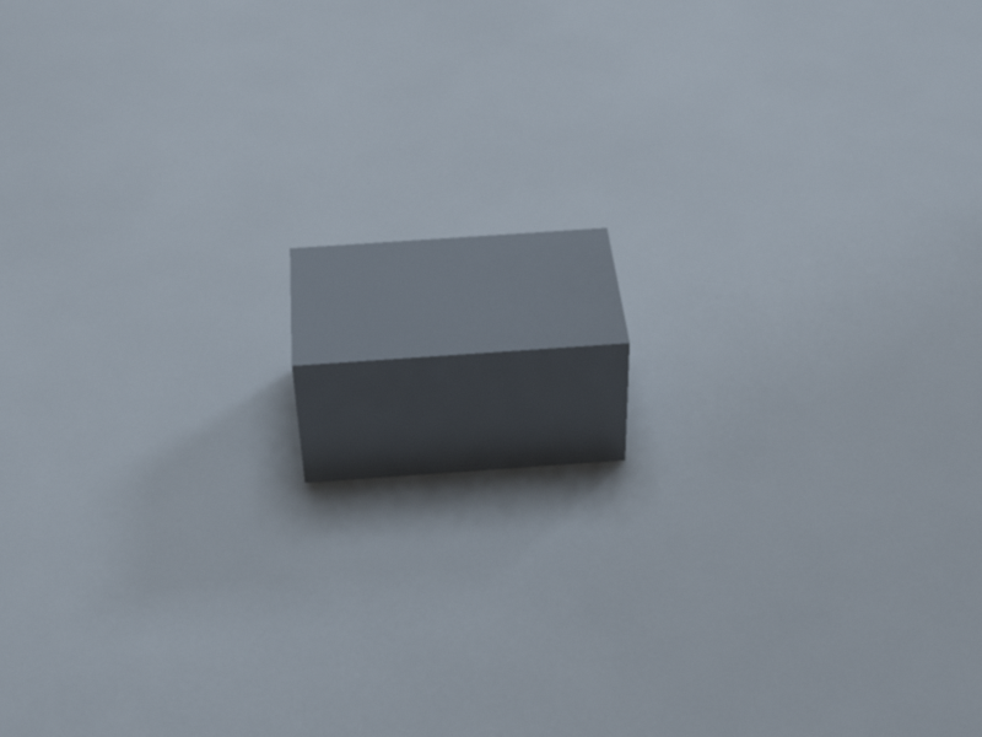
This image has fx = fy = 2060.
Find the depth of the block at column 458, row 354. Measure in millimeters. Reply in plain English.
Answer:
The distance between the lens and the block at column 458, row 354 is 361 millimeters.
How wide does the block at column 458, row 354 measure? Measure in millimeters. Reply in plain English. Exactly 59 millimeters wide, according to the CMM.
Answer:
Measured across, the block at column 458, row 354 comes to 59 millimeters.
